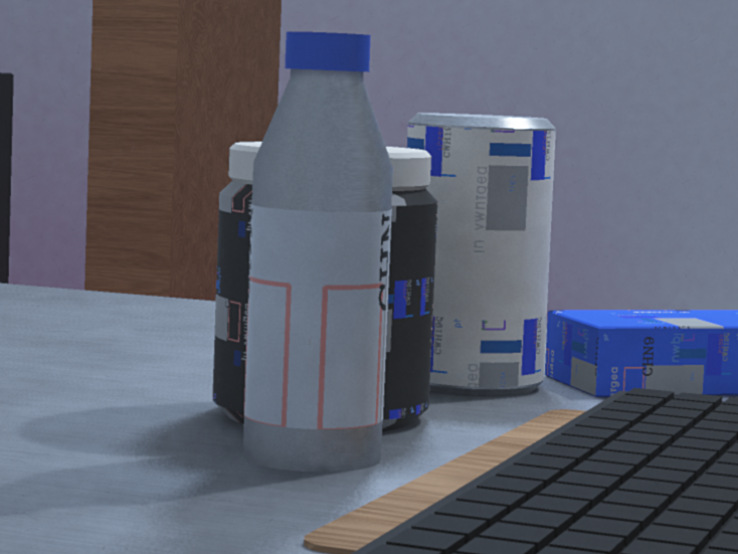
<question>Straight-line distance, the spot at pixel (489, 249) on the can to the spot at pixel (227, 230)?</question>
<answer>about 13.4 cm</answer>
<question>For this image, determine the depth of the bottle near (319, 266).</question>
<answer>about 64.7 cm</answer>
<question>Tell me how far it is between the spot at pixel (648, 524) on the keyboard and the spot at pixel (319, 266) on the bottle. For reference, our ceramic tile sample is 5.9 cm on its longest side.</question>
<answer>about 17.1 cm</answer>
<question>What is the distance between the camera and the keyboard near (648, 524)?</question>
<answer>about 52.5 cm</answer>
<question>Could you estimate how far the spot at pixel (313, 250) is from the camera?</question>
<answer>about 64.6 cm</answer>
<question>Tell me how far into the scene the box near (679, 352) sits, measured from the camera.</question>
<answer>about 84.4 cm</answer>
